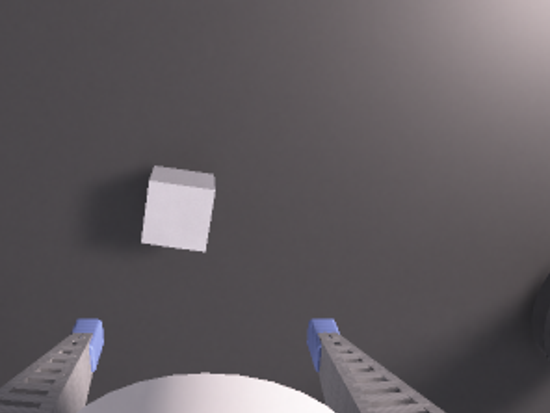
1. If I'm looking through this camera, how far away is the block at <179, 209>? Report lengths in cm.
28.4 centimeters
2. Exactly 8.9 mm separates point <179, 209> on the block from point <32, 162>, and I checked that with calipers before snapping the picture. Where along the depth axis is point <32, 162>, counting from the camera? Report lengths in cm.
30 centimeters
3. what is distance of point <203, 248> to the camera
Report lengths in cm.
29.2 centimeters
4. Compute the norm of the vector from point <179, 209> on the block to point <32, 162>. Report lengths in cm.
It looks closer to 8.9 centimeters, so I'd double-check that 8.9 mm.
